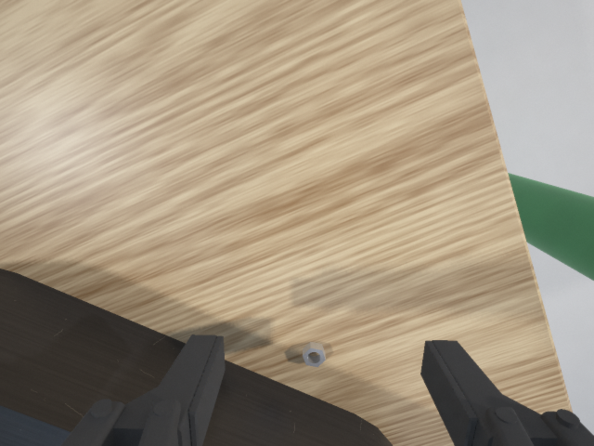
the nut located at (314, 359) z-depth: 0.17 m
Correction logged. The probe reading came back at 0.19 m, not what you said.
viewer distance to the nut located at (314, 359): 0.19 m
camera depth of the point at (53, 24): 0.15 m
